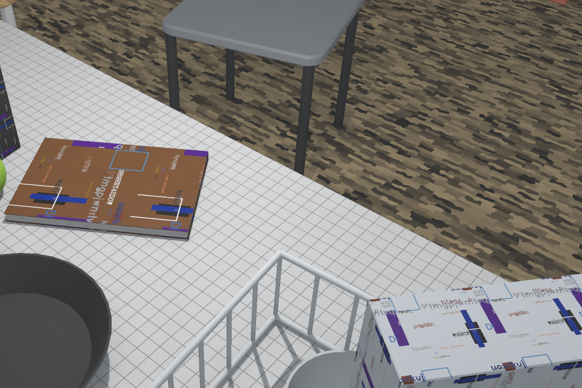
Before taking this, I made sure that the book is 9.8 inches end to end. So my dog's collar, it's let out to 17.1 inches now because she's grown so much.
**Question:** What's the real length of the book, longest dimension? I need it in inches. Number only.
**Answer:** 9.8

